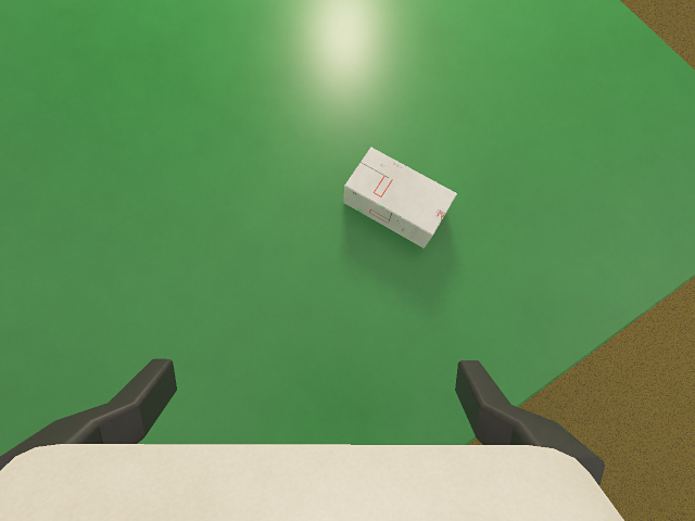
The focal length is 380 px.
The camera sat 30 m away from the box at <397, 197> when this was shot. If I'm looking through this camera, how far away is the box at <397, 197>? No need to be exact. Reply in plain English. Roughly 30cm. The 30 m figure must have the wrong number or unit.
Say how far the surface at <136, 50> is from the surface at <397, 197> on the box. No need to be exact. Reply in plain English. About 31cm apart.
